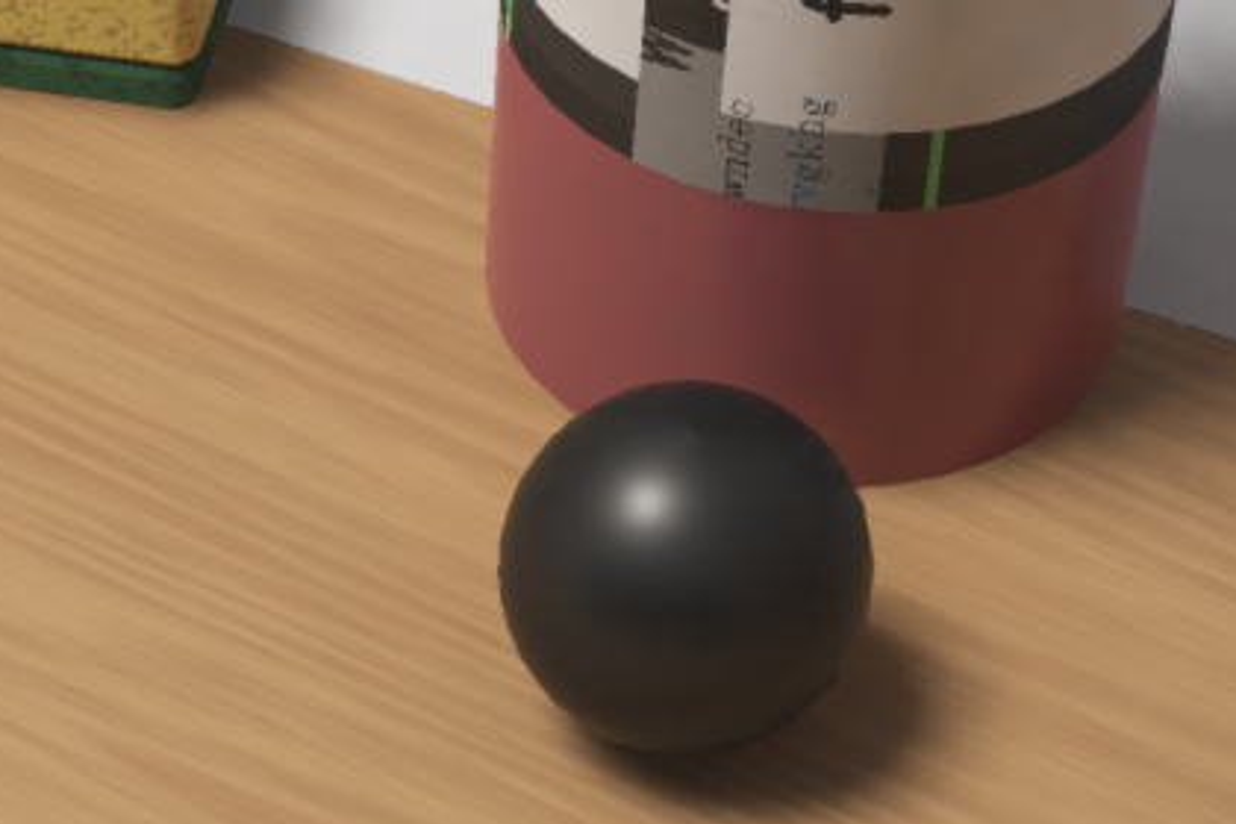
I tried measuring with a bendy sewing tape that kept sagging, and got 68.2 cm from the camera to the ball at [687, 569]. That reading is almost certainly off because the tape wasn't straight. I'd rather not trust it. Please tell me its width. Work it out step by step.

Depth ≈ 53.3 cm
Endpoints: (498, 567), (872, 567)
Apparent span = 872 − 498 = 374 px
Focal length ≈ 5100 px
True span = depth × apparent span / focal length = 53.3 × 374 / 5100 = 3.9 cm
